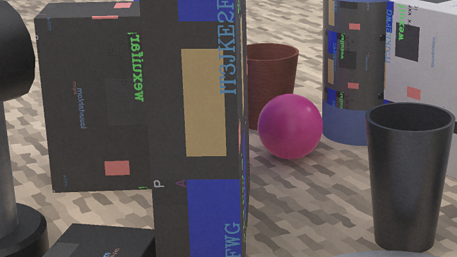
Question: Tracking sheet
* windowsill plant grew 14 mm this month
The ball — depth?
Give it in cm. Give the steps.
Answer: Actual span ≈ 6.5 cm
Endpoints: (257, 126), (322, 126)
Apparent span = 322 - 257 = 65 px
Focal length ≈ 820 px
Distance = focal length × actual span / apparent span = 820 × 6.5 / 65 = 82.0 cm
